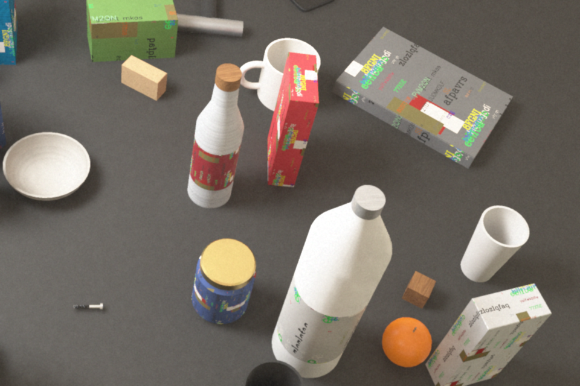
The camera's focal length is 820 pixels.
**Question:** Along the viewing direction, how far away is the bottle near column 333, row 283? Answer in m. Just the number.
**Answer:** 0.828

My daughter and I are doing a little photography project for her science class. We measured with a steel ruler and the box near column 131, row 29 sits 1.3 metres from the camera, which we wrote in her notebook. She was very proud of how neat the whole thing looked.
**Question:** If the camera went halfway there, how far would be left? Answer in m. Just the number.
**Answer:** 0.65

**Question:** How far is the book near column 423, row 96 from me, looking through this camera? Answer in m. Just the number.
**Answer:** 1.387

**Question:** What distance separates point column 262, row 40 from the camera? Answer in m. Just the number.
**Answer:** 1.44

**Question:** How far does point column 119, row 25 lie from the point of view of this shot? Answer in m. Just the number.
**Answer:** 1.288

